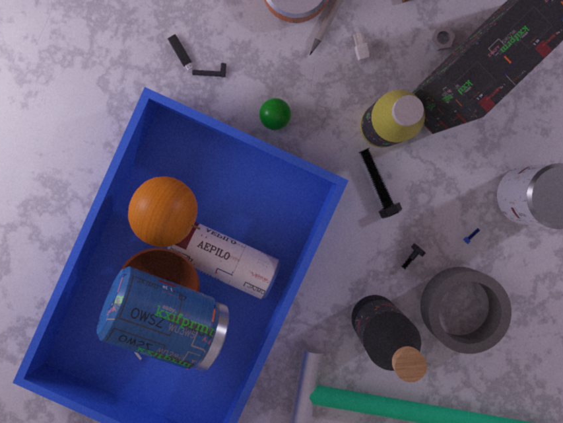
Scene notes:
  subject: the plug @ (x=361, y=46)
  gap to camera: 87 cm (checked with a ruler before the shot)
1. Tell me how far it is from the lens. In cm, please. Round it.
87
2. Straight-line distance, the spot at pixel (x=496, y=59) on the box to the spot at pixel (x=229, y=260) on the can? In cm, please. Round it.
39
